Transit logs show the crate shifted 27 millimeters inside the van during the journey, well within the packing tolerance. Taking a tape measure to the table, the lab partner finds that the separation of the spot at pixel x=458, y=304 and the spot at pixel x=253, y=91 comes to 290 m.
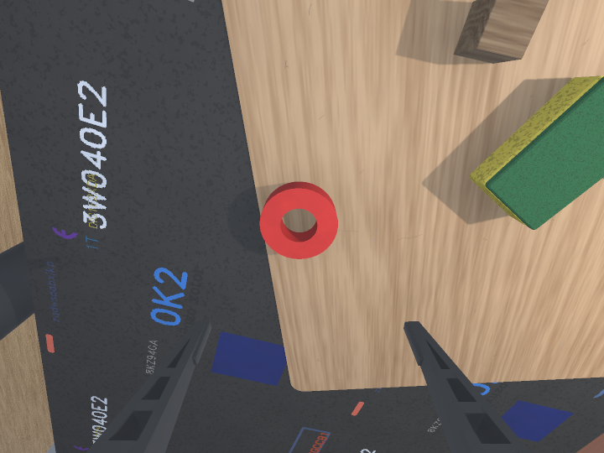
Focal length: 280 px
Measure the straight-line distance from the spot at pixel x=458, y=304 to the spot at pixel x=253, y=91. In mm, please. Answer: I think there's been a mix-up: it looks like 290 millimeters, not 290 m.
